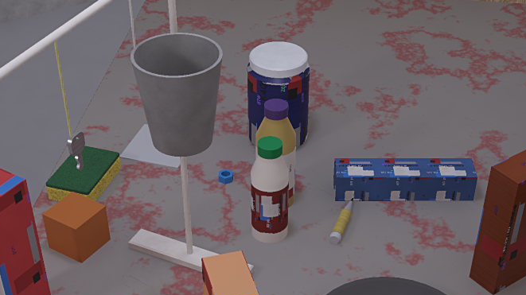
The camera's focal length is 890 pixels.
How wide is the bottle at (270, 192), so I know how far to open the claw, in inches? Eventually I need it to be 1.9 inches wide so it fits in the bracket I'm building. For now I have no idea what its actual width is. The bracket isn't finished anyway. 1.8
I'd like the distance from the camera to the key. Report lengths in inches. 31.2
